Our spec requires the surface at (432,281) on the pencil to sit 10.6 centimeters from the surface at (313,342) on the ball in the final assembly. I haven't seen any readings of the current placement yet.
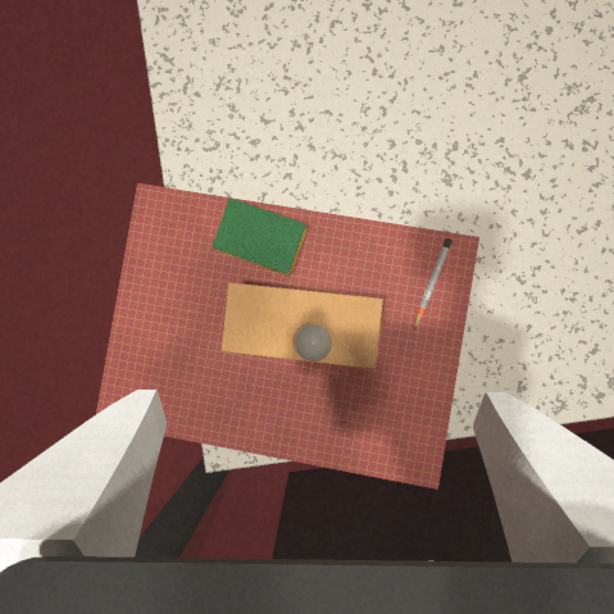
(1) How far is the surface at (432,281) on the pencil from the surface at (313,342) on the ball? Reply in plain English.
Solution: Straight-line distance, the surface at (432,281) on the pencil to the surface at (313,342) on the ball: 19.6 centimeters.
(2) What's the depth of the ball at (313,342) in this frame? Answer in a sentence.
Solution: The camera sees the ball at (313,342) at a depth of 42.2 centimeters.
